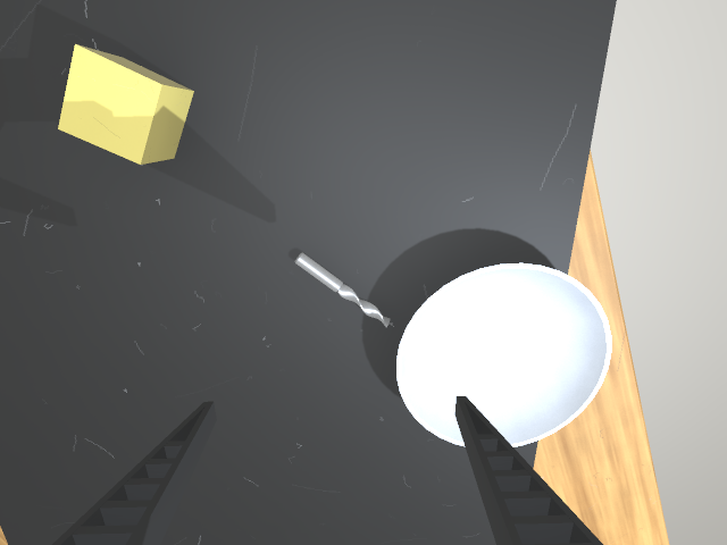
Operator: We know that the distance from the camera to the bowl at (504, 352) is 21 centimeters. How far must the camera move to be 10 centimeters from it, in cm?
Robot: 11 centimeters
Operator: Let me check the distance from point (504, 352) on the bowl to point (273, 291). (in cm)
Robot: 12.1 centimeters
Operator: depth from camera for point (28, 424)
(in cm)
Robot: 22.5 centimeters
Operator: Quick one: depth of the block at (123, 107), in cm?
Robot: 14.4 centimeters
